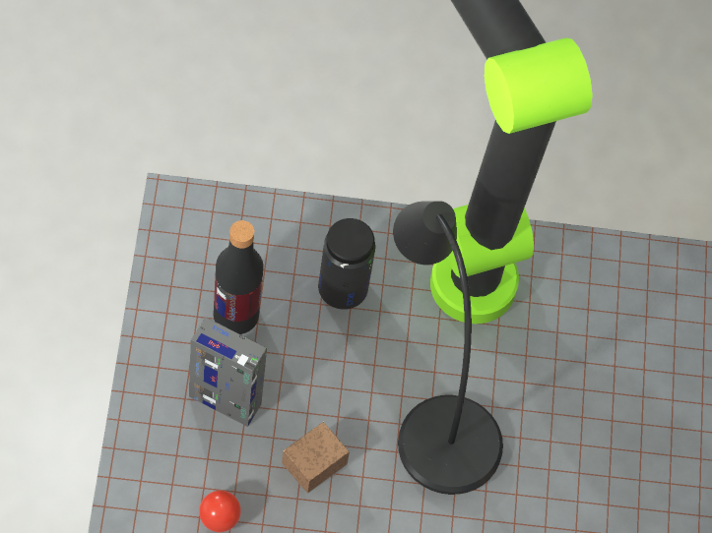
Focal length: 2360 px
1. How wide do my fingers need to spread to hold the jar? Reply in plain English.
The jar has a width of 0.06 m.
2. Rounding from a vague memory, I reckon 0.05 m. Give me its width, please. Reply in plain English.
The width of the jar is 0.06 m.
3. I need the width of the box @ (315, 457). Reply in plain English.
The box @ (315, 457) measures 0.07 m across.
